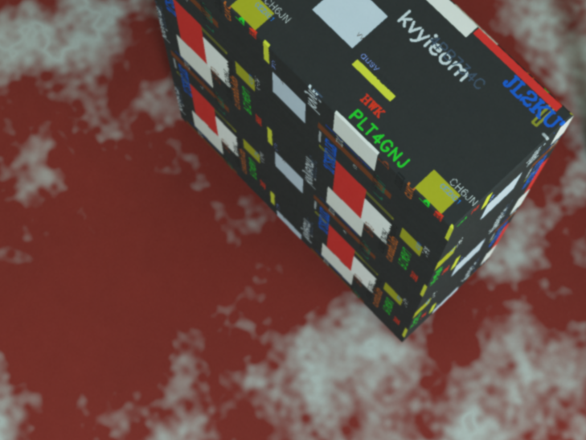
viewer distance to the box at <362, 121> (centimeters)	46
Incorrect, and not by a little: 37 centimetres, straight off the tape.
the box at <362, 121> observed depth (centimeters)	37
